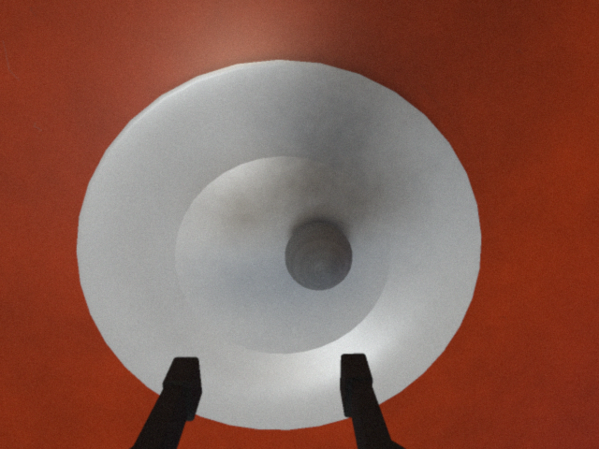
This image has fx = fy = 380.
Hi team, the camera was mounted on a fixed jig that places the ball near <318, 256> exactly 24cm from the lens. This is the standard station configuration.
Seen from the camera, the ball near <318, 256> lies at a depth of 24cm.
